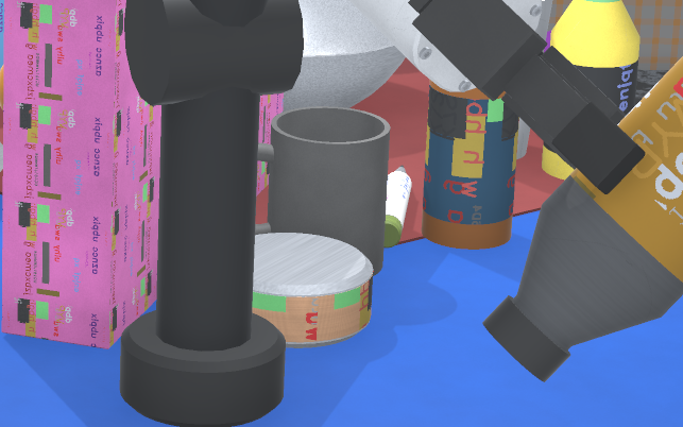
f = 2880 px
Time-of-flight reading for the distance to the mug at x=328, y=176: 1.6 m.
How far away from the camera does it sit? 1.6 m
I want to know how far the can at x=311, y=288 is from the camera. approx. 1.52 m
